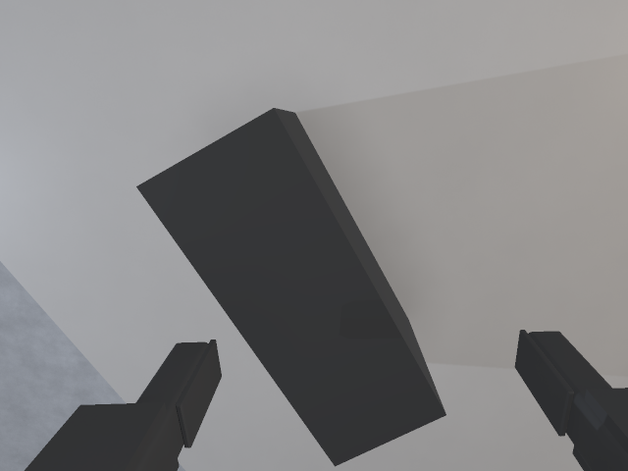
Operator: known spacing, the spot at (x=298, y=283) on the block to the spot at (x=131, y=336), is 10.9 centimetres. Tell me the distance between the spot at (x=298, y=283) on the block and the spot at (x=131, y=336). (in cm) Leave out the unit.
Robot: 10.9
